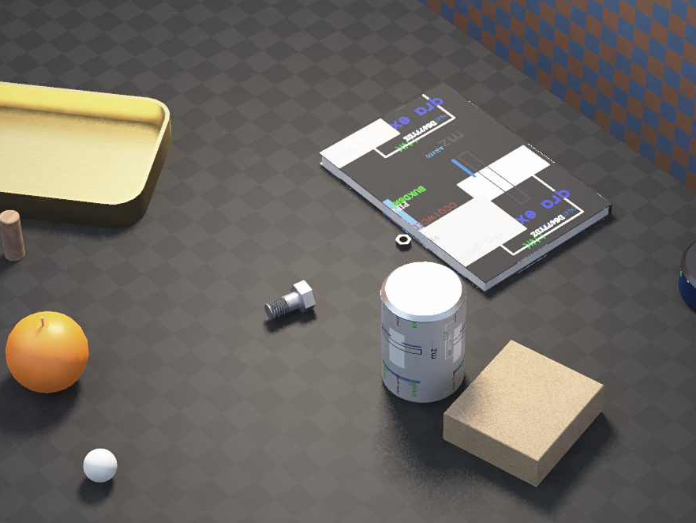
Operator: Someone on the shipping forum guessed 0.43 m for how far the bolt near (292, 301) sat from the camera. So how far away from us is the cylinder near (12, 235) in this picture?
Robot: 2.18 m
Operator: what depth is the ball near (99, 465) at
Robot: 1.98 m
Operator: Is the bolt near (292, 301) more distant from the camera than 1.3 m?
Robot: Yes
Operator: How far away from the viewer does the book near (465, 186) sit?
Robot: 2.24 m
